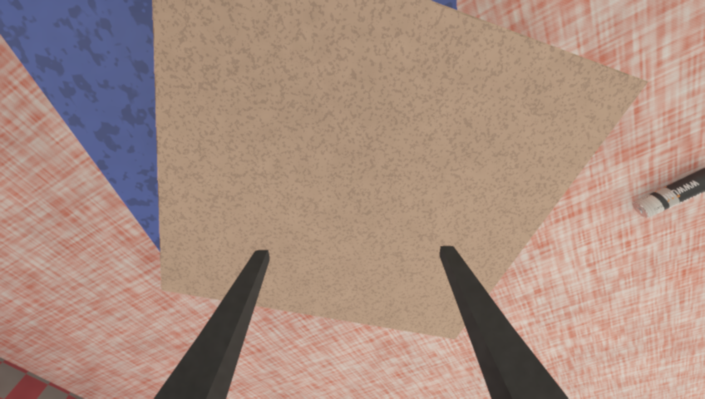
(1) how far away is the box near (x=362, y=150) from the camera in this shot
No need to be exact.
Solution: 16 centimetres
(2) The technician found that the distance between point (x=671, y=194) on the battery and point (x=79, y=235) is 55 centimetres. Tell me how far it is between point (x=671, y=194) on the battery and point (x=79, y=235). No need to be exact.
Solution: 55 centimetres
